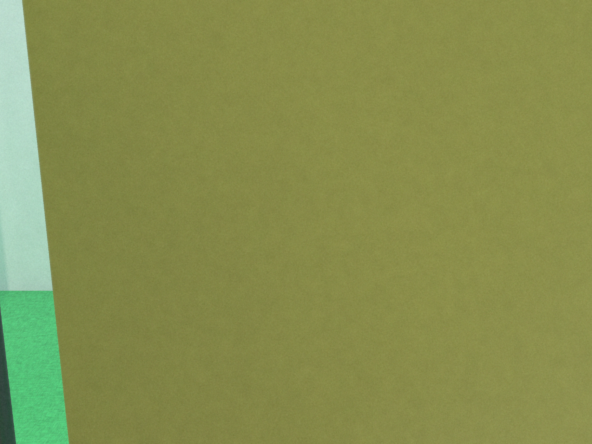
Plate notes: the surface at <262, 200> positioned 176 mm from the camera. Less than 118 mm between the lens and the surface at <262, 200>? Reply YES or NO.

NO

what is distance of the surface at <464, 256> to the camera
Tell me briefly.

Depth: 162 mm.

